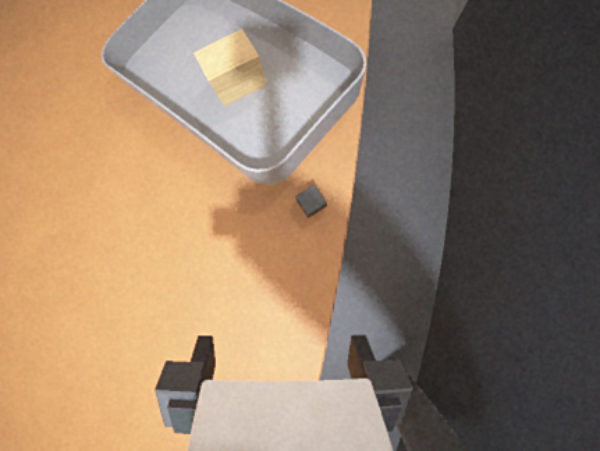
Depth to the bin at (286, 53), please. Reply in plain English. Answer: Roughly 43.1 centimeters.
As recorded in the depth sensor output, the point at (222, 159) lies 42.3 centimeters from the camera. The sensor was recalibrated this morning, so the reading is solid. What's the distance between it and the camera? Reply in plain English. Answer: I'll go with the given 42.3 centimeters.
